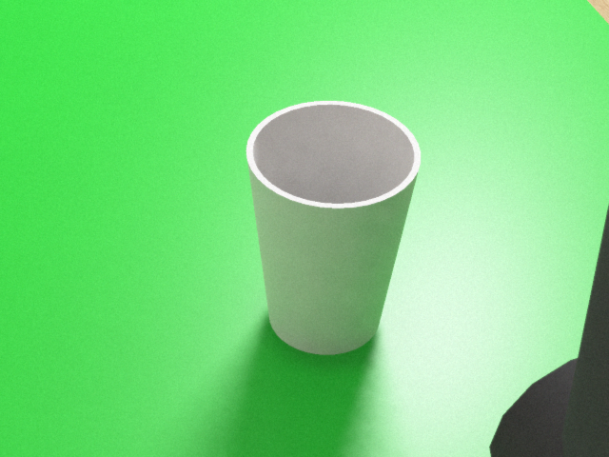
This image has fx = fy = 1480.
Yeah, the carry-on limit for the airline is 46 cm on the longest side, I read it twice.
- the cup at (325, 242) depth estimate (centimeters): 68
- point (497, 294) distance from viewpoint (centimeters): 78
